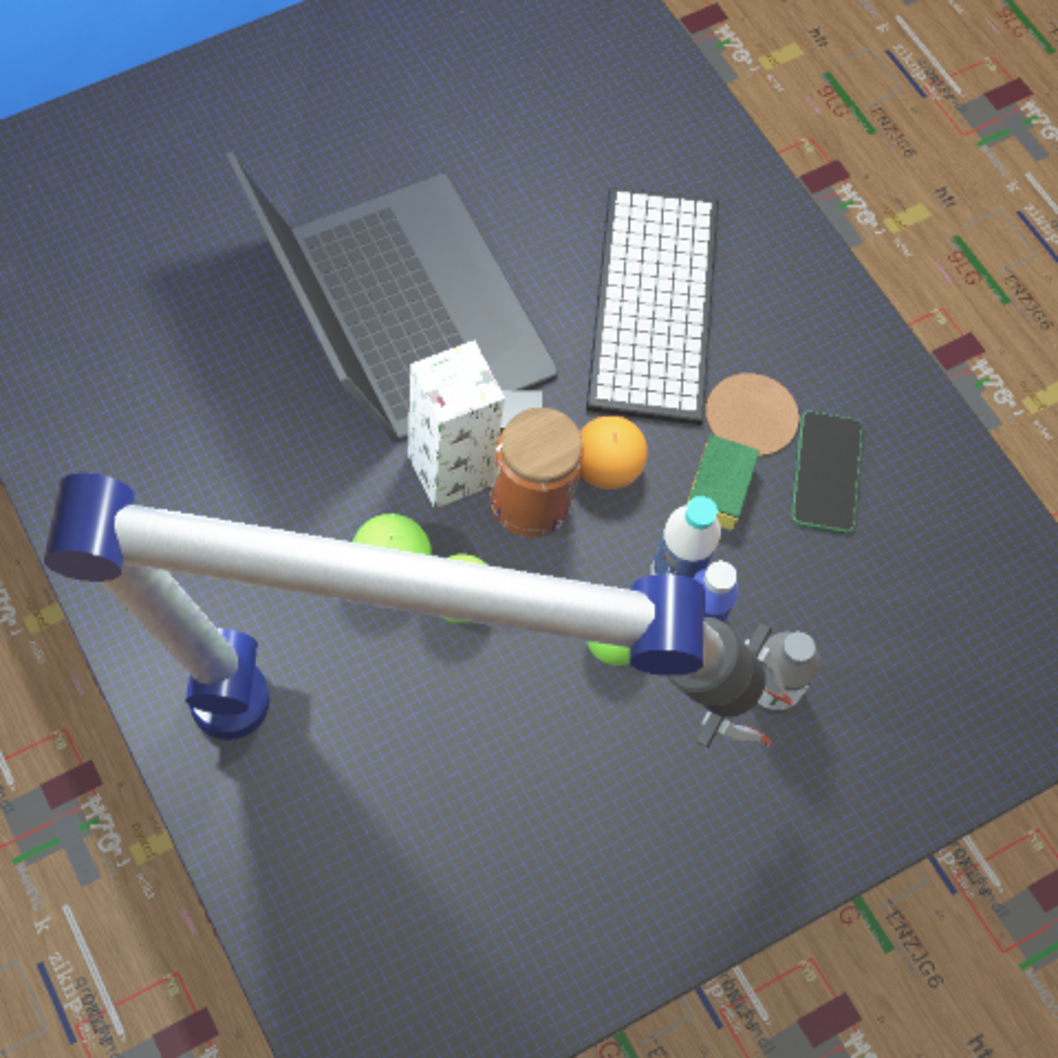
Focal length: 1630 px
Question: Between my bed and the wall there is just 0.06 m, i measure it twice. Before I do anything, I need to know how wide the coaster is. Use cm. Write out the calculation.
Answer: Depth ≈ 183.5 cm
Opposite edges: (710, 392), (795, 430)
Size in the image = sqrt((795 - 710)^2 + (430 - 392)^2) = 93 px
Actual size = depth * size in the image / focal length = 183.5 * 93 / 1630 = 10.5 cm
